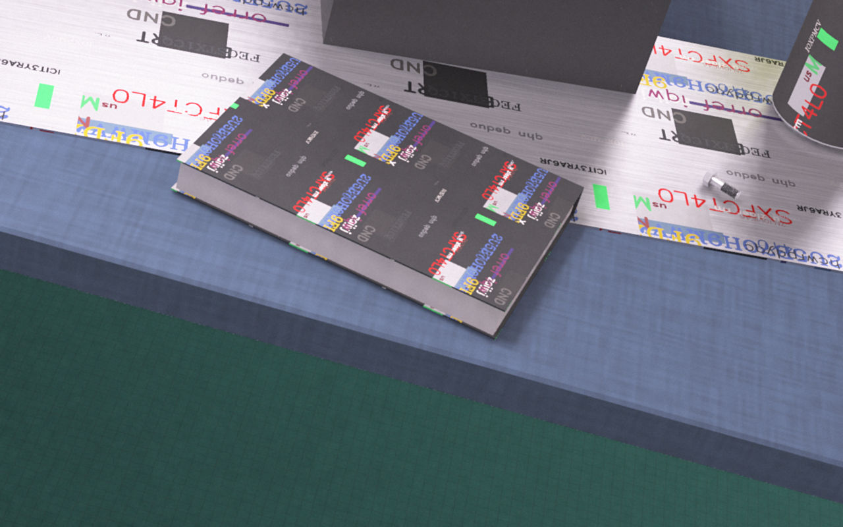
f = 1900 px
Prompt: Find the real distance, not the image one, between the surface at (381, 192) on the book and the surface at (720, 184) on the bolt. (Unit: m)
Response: It comes to 0.227 meters.

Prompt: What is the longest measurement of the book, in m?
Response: 0.192 meters.

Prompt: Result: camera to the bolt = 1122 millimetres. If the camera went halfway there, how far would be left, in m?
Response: It works out to 0.561 meters.

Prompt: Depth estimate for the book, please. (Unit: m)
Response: That's 1.013 meters.

